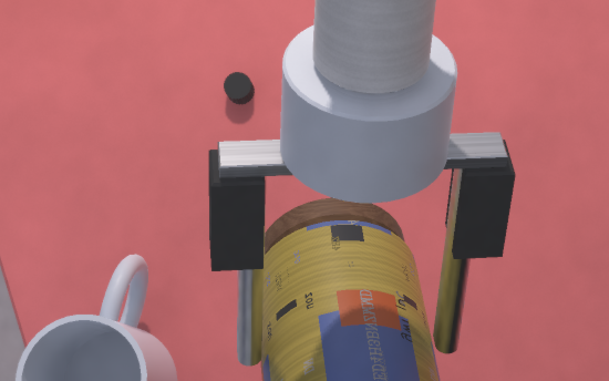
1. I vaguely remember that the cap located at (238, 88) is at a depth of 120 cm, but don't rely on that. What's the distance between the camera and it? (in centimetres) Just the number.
87.3
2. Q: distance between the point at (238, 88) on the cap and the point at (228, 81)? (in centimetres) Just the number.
0.7
